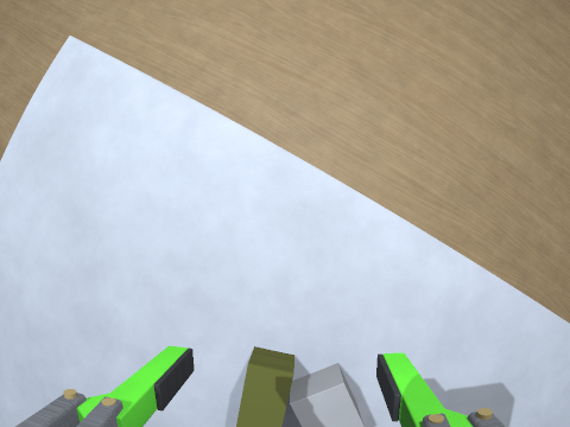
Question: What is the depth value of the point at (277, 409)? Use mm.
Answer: 254

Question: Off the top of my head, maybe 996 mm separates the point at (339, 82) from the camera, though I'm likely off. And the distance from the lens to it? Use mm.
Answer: 1013

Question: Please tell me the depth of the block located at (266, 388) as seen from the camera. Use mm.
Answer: 255

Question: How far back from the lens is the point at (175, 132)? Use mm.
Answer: 305

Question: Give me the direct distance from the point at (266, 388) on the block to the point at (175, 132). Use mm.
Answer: 219

